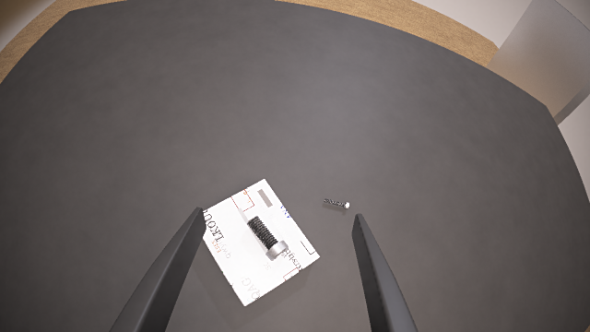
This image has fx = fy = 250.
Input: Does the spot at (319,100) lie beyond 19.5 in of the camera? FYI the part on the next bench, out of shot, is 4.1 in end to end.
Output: No
